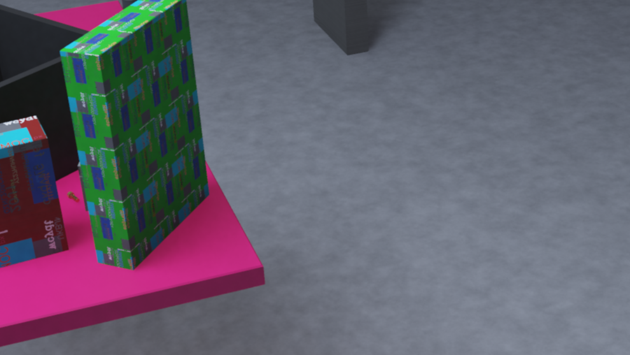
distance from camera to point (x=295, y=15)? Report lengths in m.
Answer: 4.63 metres.
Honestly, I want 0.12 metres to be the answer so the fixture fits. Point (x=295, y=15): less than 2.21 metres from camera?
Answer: No.
